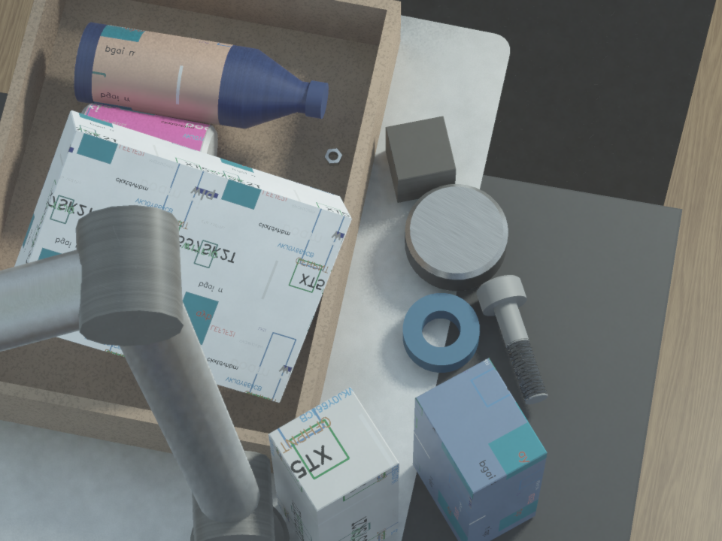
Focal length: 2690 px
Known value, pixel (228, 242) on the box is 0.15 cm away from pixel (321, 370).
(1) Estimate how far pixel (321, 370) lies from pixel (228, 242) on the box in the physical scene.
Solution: It looks closer to 0.15 m, so I'd double-check that 0.15 cm.
